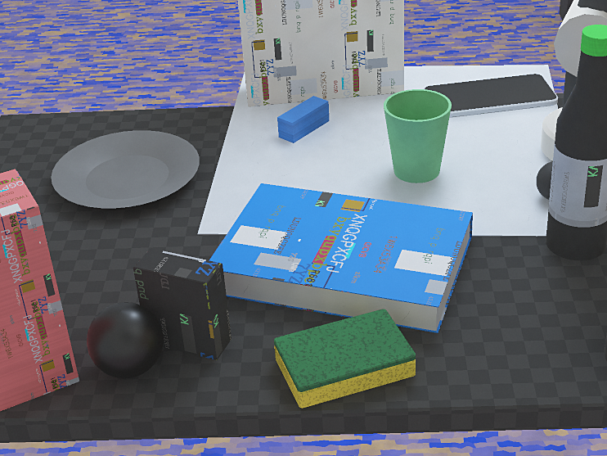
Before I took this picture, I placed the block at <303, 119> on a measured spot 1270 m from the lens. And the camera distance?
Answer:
1270 m can't be right. It looks like about 1270 mm.
